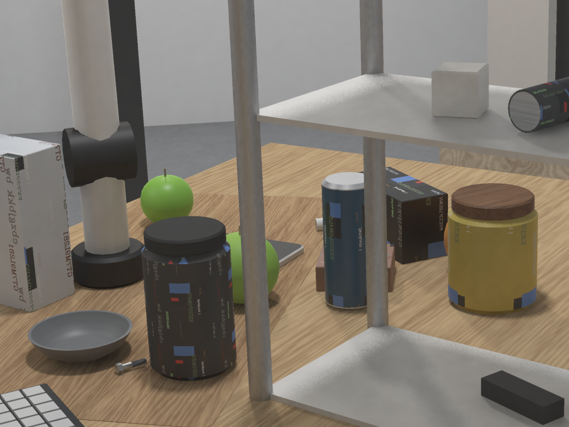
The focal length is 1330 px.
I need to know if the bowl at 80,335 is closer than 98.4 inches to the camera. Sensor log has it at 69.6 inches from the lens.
Yes.

